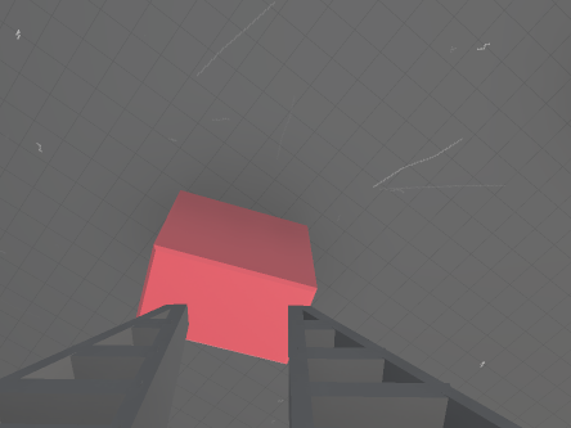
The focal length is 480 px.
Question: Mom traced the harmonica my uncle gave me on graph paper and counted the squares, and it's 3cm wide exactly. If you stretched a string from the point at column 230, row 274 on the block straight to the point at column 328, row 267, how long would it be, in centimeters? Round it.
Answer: 6cm

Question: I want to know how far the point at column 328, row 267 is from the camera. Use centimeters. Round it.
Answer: 20cm

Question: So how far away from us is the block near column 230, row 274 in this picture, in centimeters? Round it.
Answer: 15cm

